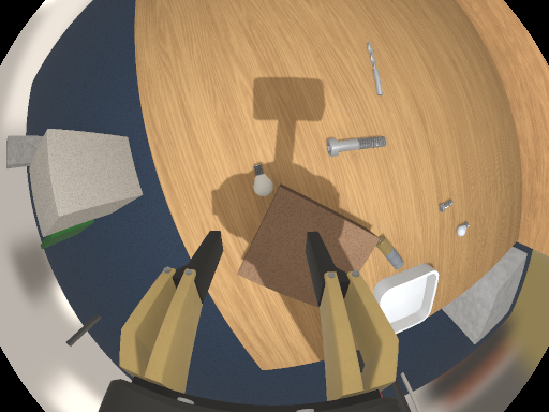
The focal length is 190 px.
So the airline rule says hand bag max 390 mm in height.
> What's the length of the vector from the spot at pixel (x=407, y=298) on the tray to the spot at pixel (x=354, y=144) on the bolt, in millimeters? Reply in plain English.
Around 328 mm, point to point.
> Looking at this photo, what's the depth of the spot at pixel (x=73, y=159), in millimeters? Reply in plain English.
The camera is 635 mm from the spot at pixel (x=73, y=159).
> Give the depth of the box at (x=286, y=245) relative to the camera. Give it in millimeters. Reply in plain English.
Maybe 235 mm.
